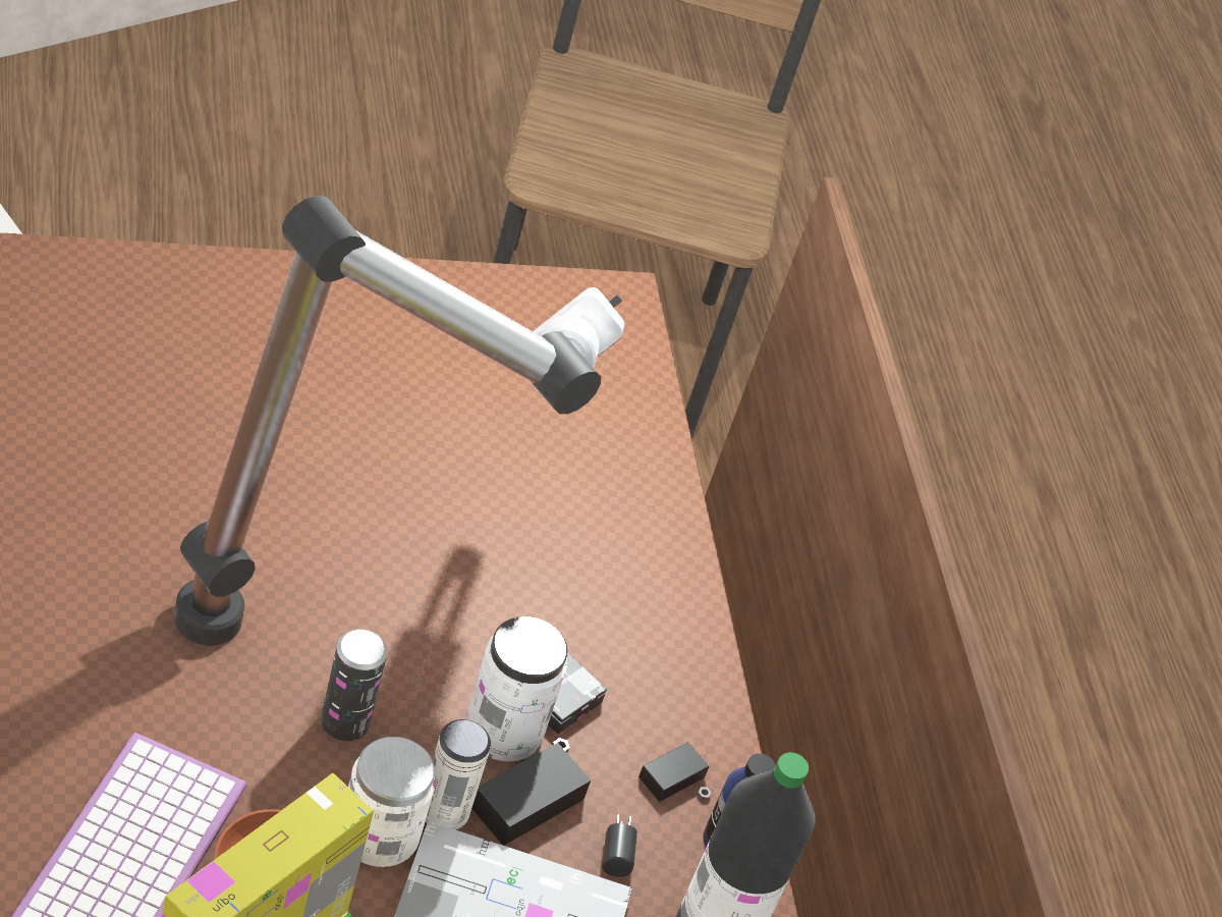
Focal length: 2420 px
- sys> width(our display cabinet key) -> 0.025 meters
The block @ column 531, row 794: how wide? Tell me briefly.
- Around 0.07 meters, I'd say.
